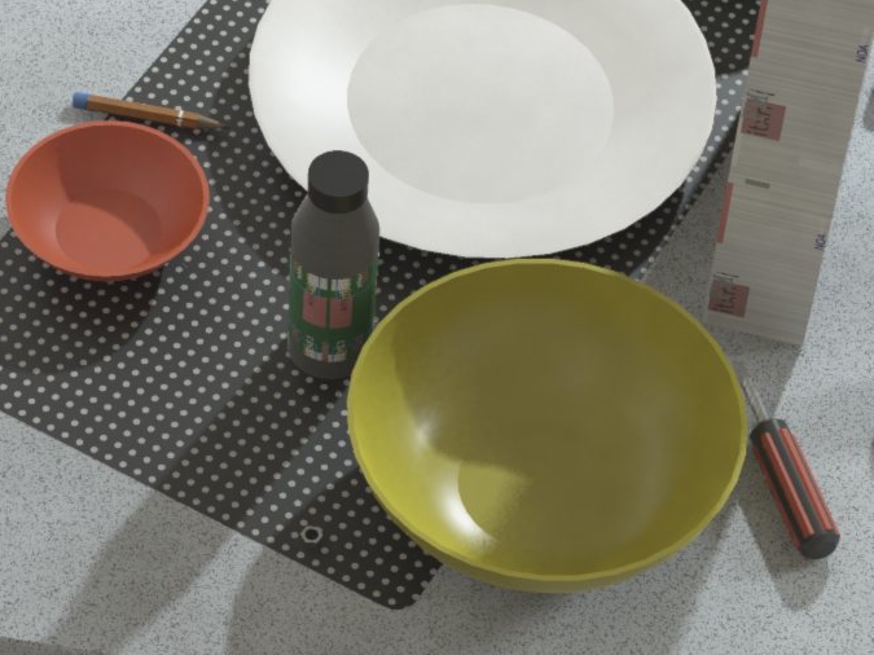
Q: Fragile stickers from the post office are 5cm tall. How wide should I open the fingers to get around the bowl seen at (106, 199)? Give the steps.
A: Depth ≈ 182.3 cm
Edges: (5, 200), (209, 200)
Size in the image = 209 - 5 = 204 px
Focal length ≈ 3480 px
True size = depth × size in the image / focal length = 182.3 × 204 / 3480 = 10.7 cm
